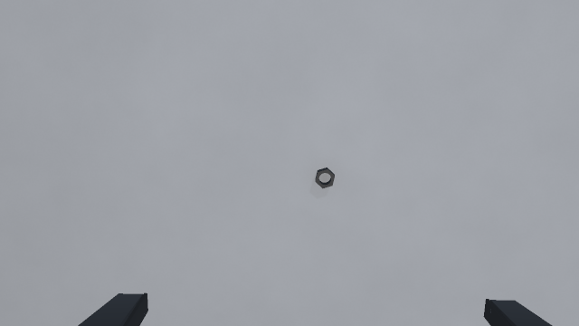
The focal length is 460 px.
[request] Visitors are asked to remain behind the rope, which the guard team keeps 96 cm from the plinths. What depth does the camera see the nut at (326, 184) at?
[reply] 25.1 cm
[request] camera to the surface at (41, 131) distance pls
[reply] 25.3 cm
